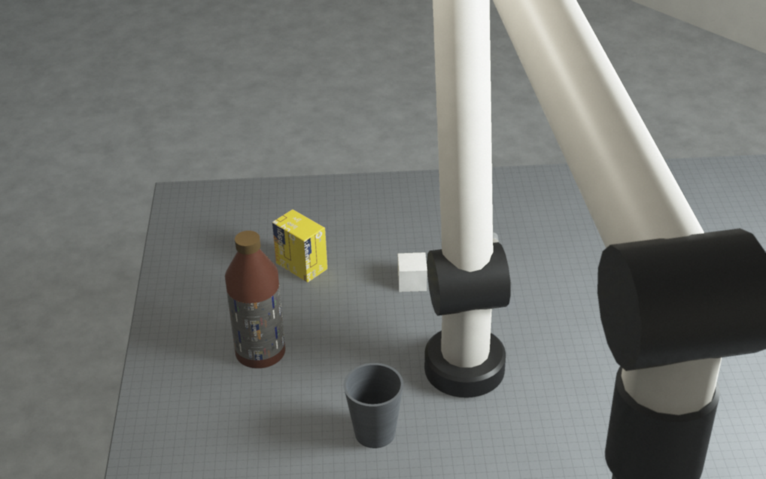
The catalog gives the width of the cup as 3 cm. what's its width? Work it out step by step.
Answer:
Physical size ≈ 3.0 cm (your figure)
There's nothing to calculate: the width is 3.0 cm.
